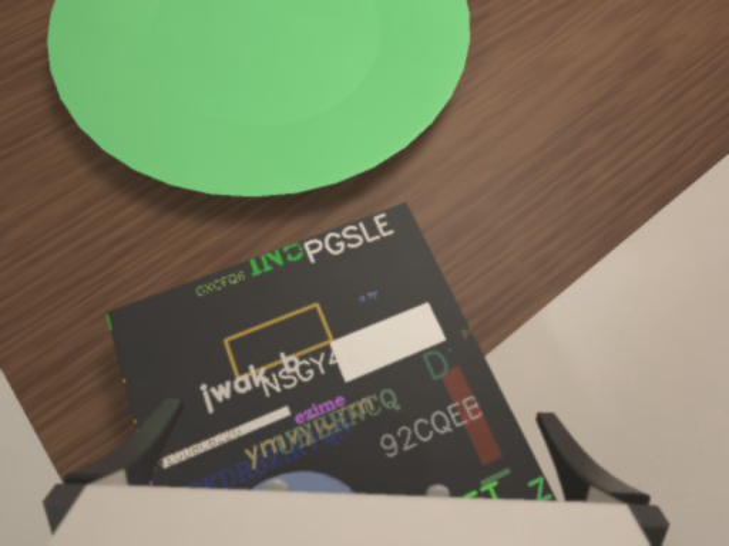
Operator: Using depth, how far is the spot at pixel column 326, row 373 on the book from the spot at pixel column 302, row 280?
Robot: 0.042 m
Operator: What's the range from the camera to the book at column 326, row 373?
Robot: 0.208 m
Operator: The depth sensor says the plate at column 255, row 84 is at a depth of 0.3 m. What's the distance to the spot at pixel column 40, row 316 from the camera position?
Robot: 0.252 m
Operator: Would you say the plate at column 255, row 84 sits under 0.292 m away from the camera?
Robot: no
